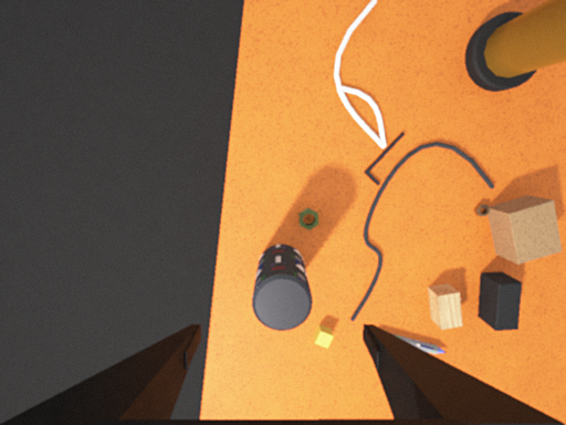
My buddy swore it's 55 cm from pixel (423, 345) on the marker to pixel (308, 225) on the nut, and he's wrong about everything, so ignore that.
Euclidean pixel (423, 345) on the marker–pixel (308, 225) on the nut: 25 cm
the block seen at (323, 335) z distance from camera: 47 cm
